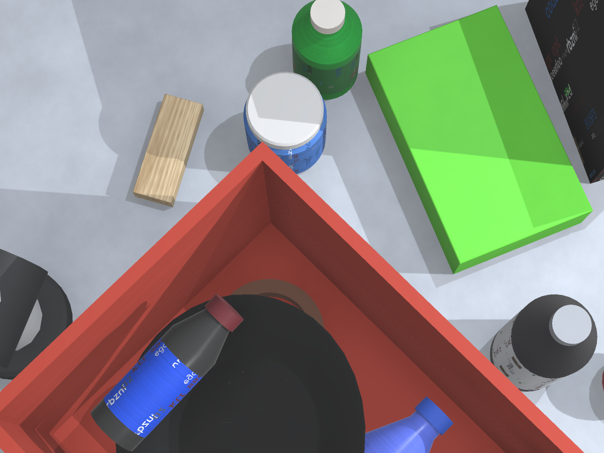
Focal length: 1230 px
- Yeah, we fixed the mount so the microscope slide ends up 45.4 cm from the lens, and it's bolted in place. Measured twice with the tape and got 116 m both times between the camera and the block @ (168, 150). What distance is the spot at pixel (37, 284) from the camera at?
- About 102.1 cm from the camera.
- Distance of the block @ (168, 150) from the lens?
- About 116 cm, going by the photo. Is 116 m a typo?
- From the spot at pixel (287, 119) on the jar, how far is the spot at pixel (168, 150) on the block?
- I'd say 13.7 cm.
